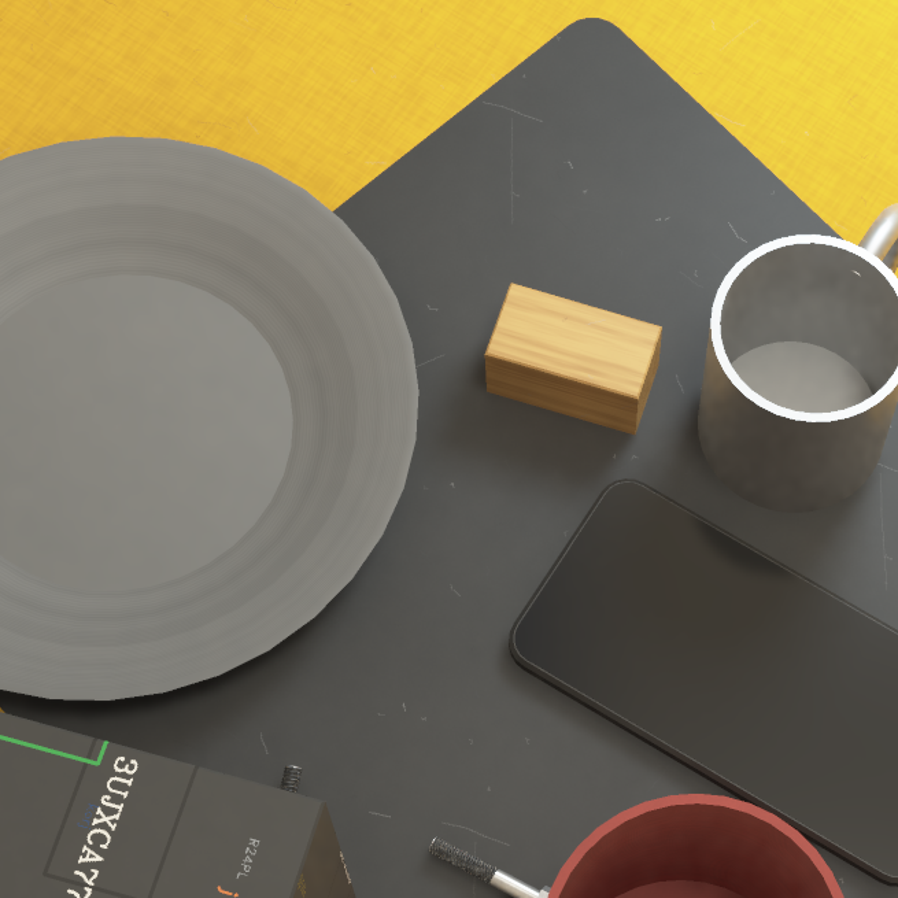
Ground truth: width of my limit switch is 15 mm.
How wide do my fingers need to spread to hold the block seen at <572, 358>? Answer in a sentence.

For the block seen at <572, 358>, the width is 39 mm.

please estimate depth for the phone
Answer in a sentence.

The phone sits 893 mm from the camera.

